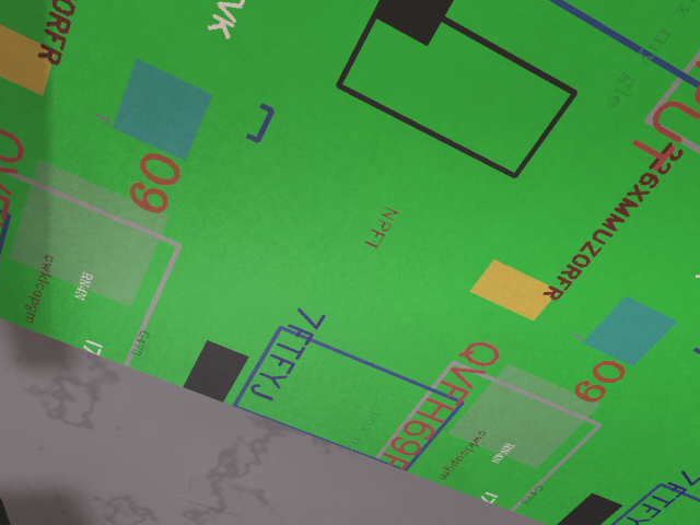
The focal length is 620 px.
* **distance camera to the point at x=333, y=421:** 0.1 metres.
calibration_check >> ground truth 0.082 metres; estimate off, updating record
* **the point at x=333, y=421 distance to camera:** 0.082 metres.
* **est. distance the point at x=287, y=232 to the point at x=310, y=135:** 0.011 metres.
